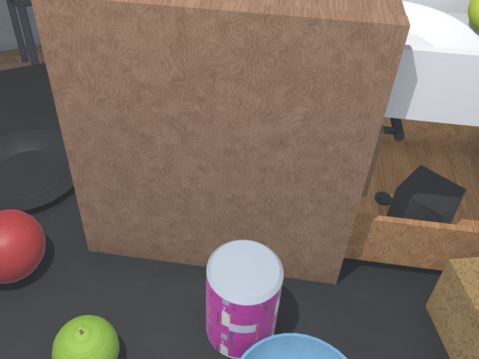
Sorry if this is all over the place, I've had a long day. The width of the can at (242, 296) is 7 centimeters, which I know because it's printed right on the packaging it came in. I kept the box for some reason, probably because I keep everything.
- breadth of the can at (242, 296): 7 centimeters
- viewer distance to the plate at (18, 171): 74 centimeters
